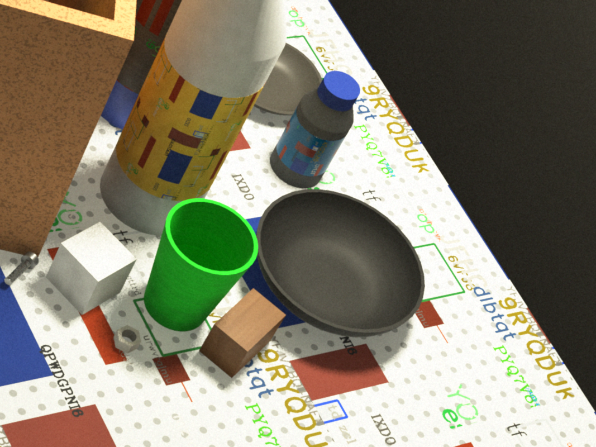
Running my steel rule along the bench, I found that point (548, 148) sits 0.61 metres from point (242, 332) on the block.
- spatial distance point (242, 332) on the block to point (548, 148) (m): 0.61
